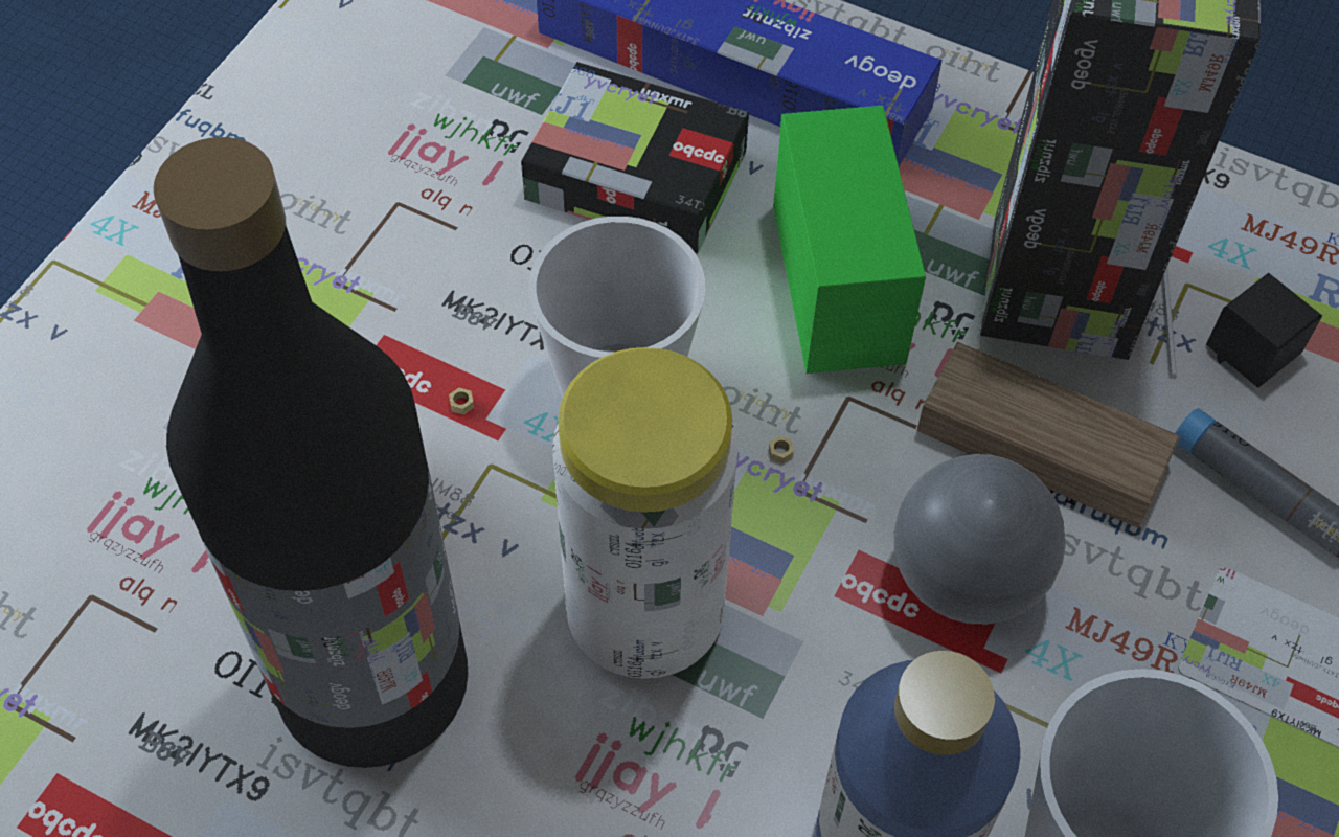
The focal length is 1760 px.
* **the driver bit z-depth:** 78.7 cm
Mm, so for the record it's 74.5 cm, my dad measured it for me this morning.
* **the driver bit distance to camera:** 74.5 cm
